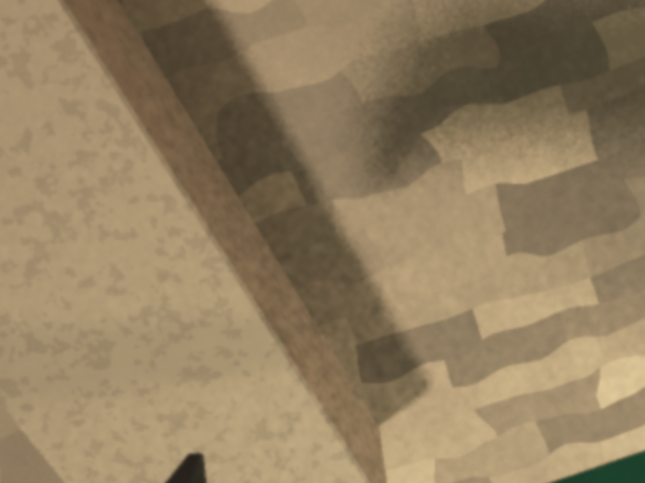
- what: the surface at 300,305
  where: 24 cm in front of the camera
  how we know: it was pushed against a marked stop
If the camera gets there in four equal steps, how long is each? 6 cm
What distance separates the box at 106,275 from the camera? 19.1 cm
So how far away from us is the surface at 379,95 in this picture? 22.6 cm
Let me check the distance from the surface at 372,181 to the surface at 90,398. 10.3 cm
